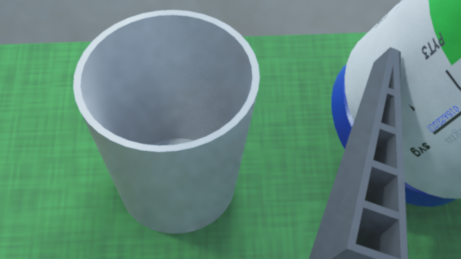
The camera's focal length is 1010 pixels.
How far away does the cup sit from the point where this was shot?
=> 496 millimetres
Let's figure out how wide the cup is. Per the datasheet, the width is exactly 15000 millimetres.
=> That 15000 millimetres doesn't fit this picture. I'd estimate 75 millimetres.
